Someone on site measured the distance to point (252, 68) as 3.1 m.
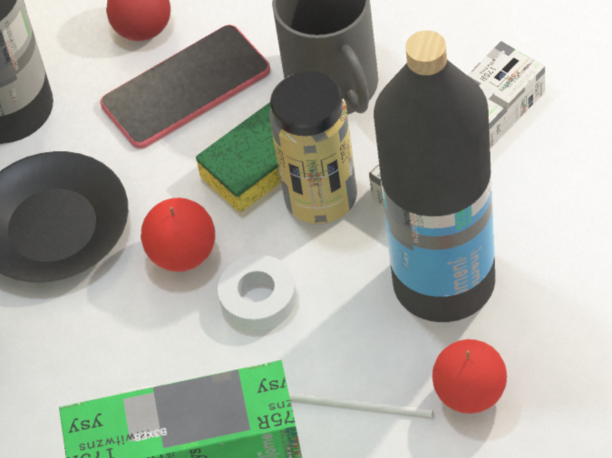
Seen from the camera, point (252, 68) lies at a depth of 3.1 m.
